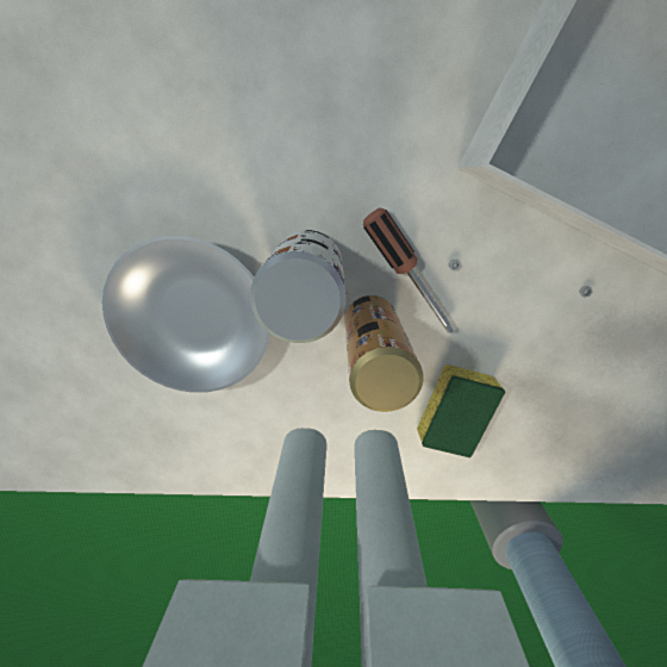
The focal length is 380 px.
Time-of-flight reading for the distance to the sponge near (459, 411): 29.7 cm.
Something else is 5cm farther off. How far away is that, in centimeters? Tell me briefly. It works out to 34.7cm.
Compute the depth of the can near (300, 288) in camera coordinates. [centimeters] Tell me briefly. The camera is separated from the can near (300, 288) by 19cm.
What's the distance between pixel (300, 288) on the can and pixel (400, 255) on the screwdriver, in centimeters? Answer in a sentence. Taking depth into account, pixel (300, 288) on the can and pixel (400, 255) on the screwdriver are 9.6cm apart.
